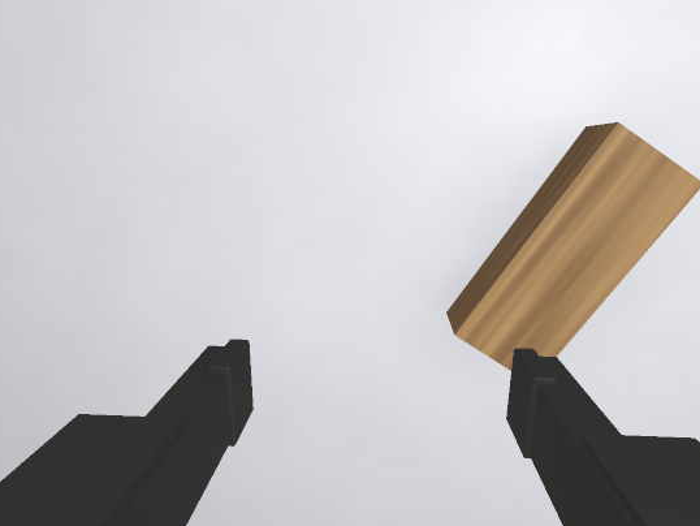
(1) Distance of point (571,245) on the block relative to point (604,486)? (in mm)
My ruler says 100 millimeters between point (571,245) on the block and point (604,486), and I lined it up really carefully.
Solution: 100 millimeters.
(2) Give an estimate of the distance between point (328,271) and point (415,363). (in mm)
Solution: Around 58 millimeters.
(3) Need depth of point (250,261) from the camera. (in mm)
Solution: Around 177 millimeters.
